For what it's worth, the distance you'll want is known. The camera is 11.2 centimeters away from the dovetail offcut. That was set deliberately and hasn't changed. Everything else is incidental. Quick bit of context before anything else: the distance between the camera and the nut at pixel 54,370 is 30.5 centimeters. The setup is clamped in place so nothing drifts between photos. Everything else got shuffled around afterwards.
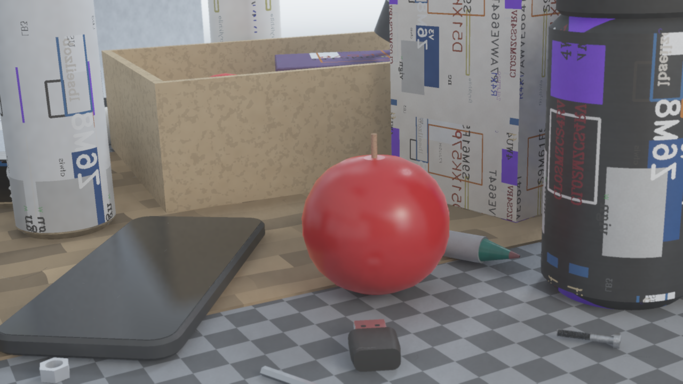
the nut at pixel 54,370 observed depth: 30.5 centimeters.
